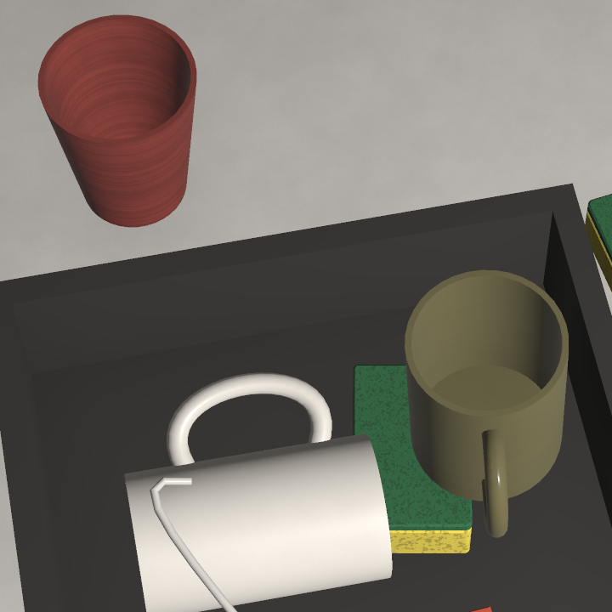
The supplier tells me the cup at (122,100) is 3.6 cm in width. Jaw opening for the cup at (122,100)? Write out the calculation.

True span = 3.6 cm (your figure)
So the width is 3.6 cm.
